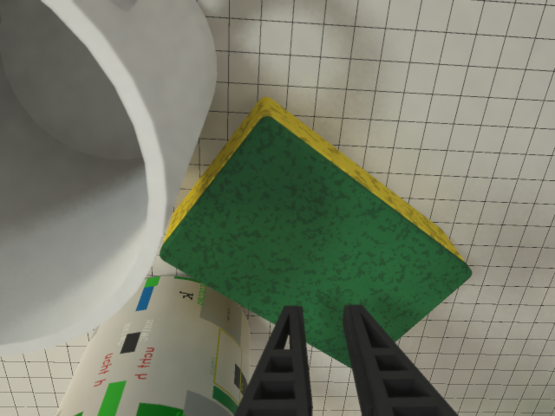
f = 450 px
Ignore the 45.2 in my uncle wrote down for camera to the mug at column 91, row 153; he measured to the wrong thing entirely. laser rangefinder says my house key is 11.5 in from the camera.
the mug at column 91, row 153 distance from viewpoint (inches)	7.1
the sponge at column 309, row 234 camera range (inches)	6.5
